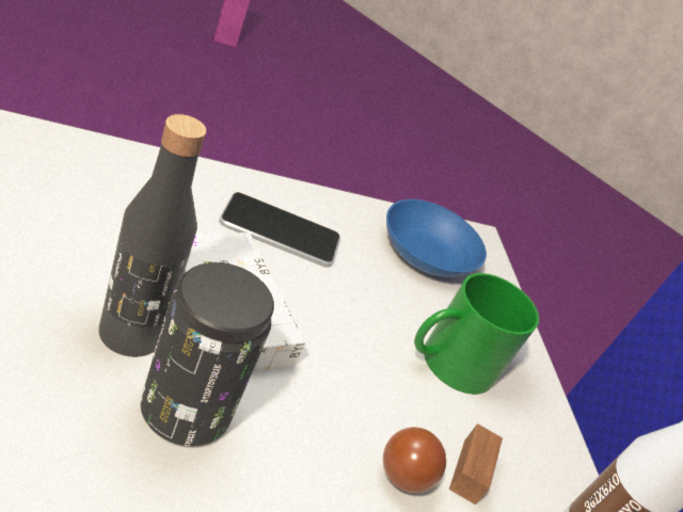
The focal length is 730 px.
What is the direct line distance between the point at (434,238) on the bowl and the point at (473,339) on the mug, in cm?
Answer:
26
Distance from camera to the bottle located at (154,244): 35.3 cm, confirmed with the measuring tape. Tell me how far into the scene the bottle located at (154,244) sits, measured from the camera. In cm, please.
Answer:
35.3
